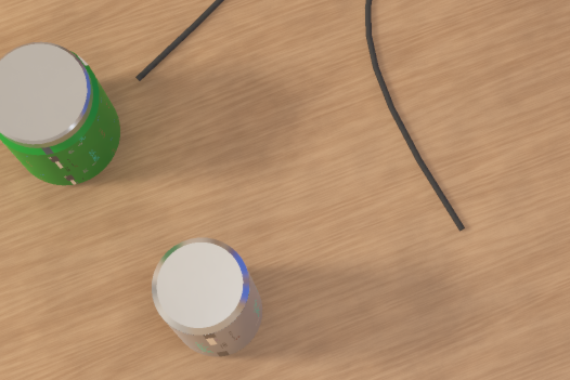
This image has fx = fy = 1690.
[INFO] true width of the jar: 7.8 centimeters
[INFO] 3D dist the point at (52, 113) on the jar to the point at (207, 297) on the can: 17 centimeters
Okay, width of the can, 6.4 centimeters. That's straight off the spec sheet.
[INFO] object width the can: 6.4 centimeters
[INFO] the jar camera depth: 117.2 centimeters
